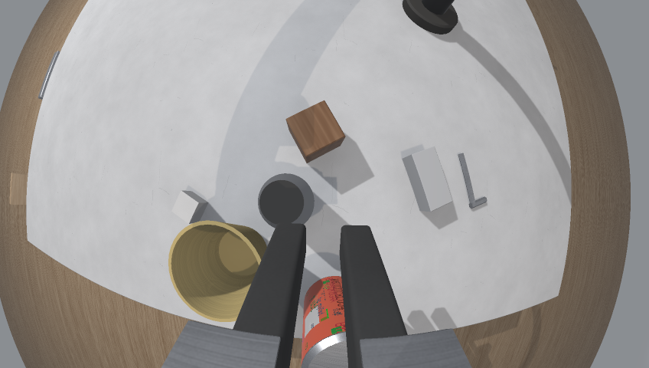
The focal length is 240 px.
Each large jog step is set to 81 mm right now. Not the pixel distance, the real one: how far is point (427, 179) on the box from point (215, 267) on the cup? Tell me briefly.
Roughly 238 mm.
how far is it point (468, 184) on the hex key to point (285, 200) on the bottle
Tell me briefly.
Close to 226 mm.
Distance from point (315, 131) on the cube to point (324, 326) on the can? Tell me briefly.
Close to 160 mm.
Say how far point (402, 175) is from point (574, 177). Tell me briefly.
approx 2015 mm
